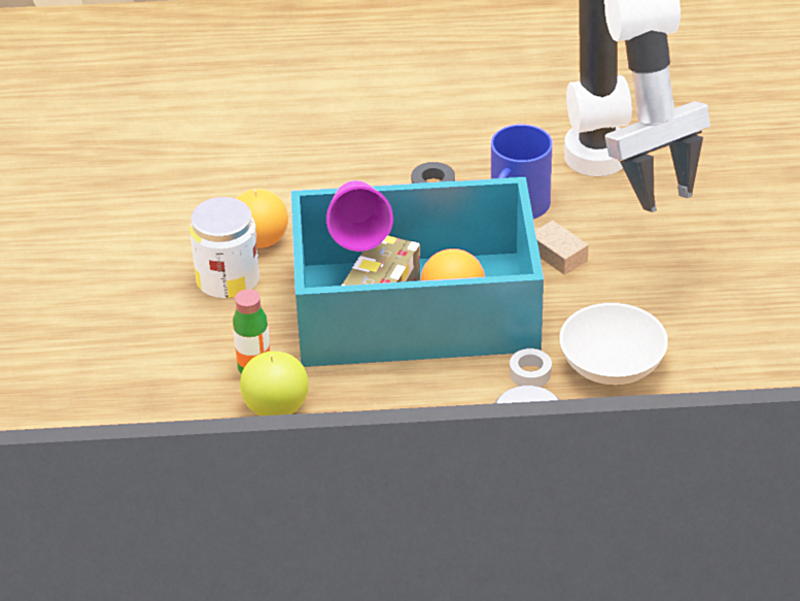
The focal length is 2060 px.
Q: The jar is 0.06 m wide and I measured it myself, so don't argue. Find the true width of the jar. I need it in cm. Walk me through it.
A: Physical size ≈ 6.0 cm (from the question)
No estimate is needed, so the answer is 6.0 cm.
